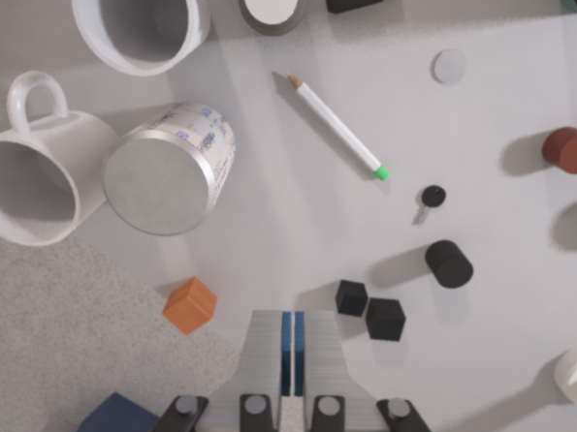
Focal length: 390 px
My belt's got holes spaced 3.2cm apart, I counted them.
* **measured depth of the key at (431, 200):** 36.6cm
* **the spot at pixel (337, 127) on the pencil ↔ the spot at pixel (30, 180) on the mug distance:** 26.9cm
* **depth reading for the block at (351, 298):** 38.9cm
